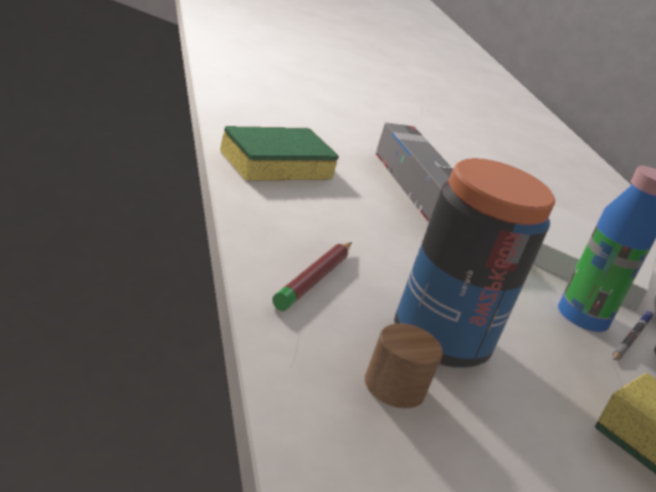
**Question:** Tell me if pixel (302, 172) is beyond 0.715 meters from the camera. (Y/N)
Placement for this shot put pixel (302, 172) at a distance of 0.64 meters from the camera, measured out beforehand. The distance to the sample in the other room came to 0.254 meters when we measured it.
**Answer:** N

